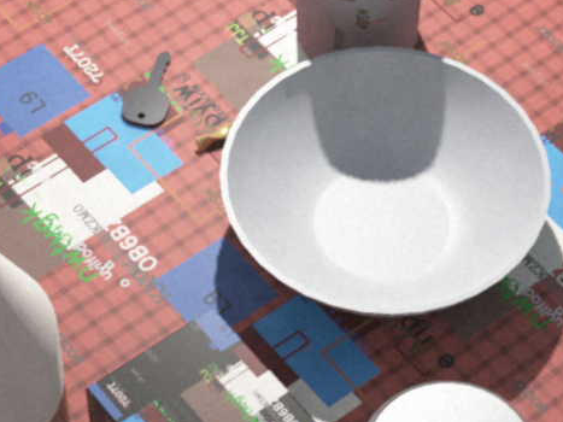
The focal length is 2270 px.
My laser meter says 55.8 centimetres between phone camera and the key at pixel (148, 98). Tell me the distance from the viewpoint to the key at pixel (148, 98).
55.8 centimetres.

